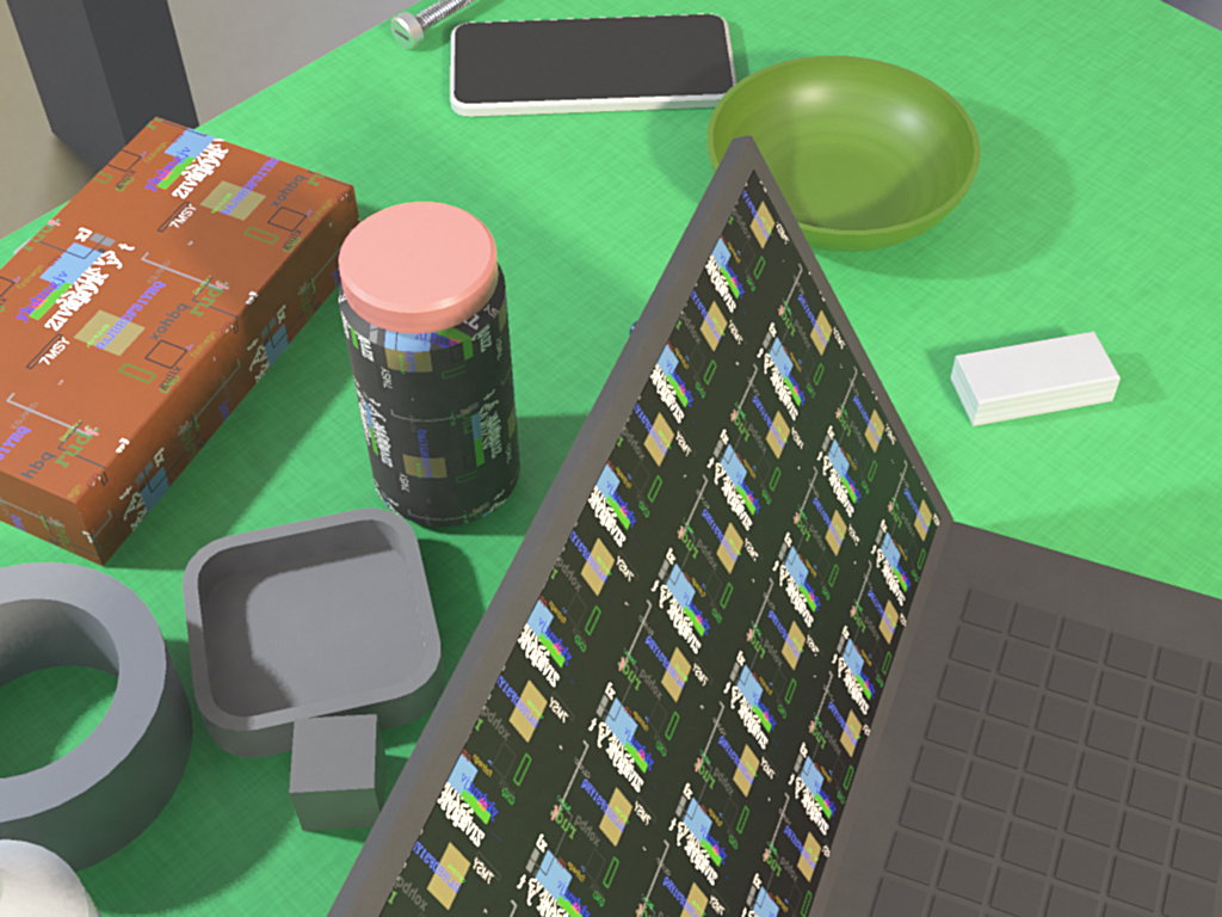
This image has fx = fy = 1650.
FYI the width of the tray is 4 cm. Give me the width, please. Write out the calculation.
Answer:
Real span ≈ 4.0 cm (as stated)
So the width is 4.0 cm.
